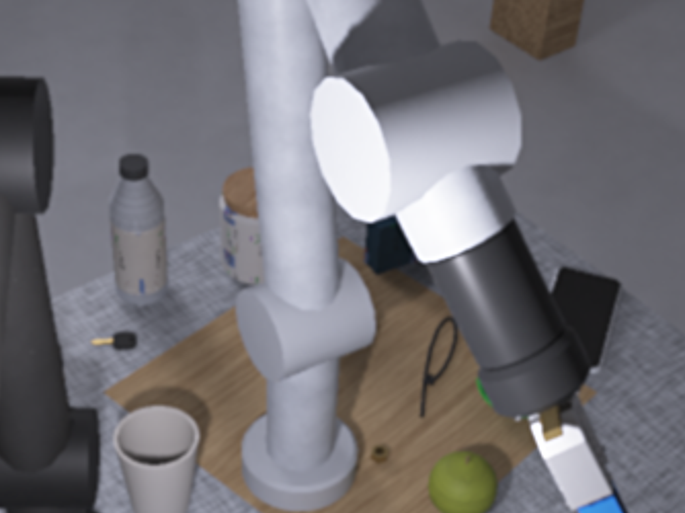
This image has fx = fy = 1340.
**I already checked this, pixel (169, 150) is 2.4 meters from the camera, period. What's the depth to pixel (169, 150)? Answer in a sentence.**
It's 2.4 meters, as stated.

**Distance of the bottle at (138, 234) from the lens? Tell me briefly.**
1.093 meters from the camera.

